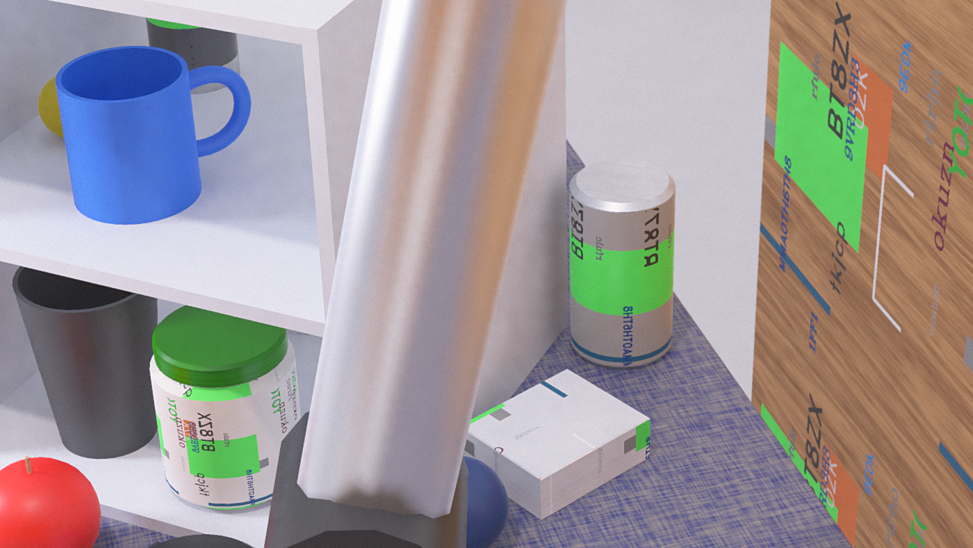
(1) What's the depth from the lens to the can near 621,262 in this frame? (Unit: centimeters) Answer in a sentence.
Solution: The camera sees the can near 621,262 at a depth of 123.4 centimeters.
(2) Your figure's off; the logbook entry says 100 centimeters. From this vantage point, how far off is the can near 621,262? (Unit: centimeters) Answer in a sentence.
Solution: The distance between the lens and the can near 621,262 is 100 centimeters.
